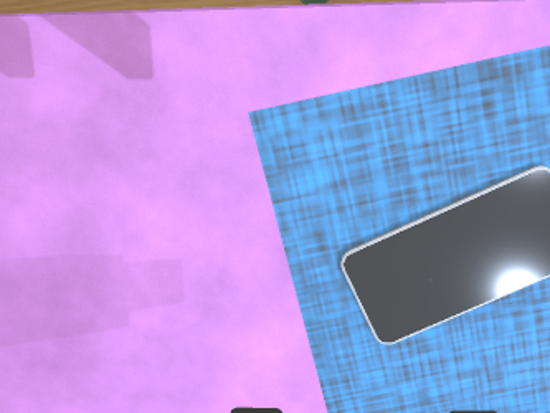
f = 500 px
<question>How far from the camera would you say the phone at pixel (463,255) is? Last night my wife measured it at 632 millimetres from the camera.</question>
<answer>That's 632 millimetres.</answer>
